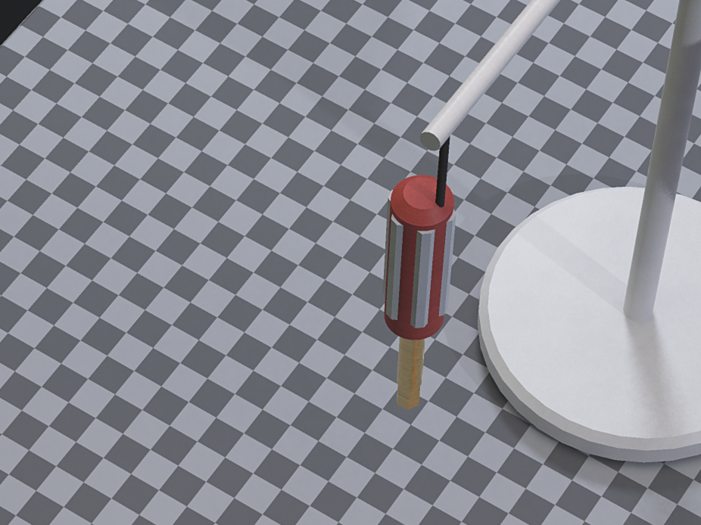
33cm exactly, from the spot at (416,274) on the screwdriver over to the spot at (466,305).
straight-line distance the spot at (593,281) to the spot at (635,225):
3.2cm
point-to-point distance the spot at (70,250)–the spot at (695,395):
25cm
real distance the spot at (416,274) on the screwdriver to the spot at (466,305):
33cm
